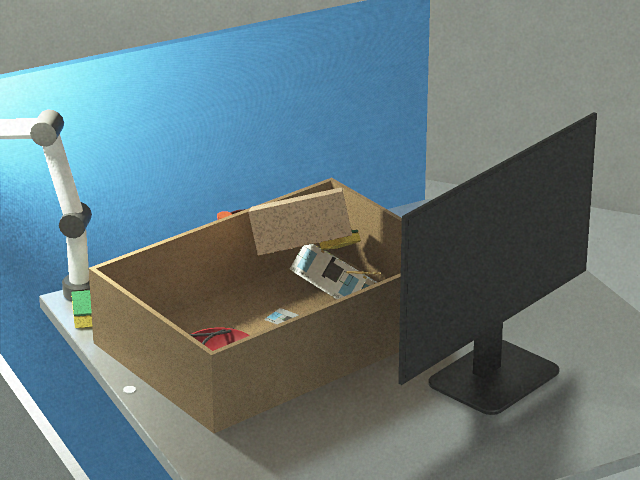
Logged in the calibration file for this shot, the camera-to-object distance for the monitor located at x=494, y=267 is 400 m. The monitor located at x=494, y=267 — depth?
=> It looks closer to 3.86 m, so I'd double-check that 400 m.
